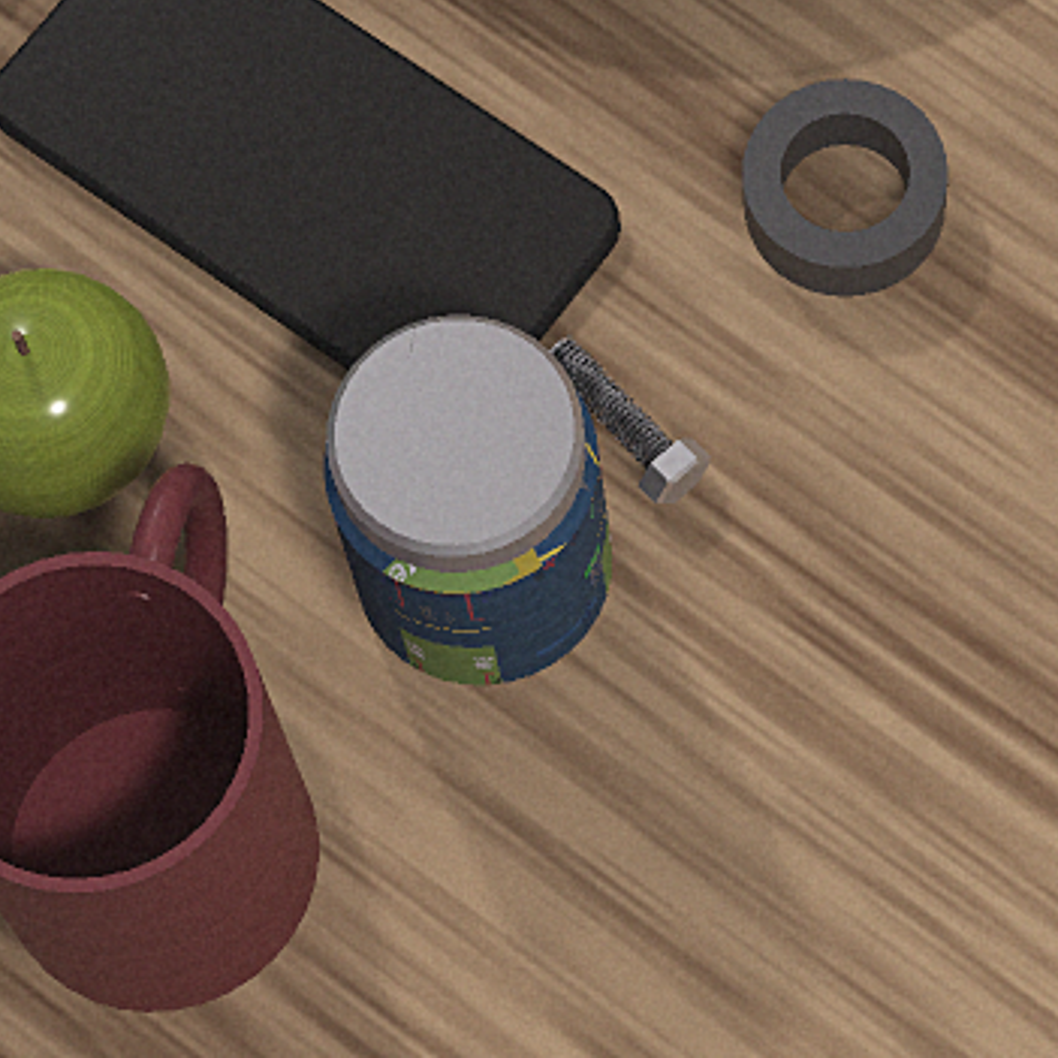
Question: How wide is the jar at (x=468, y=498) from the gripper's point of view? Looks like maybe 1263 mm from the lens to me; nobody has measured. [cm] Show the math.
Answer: Depth ≈ 97.2 cm
Edges: (341, 540), (597, 460)
Size in pixels = √((597 - 341)² + (540 - 460)²) = 268 px
Focal length ≈ 4320 px
True size = depth · size in pixels / focal length = 97.2 · 268 / 4320 = 6.0 cm
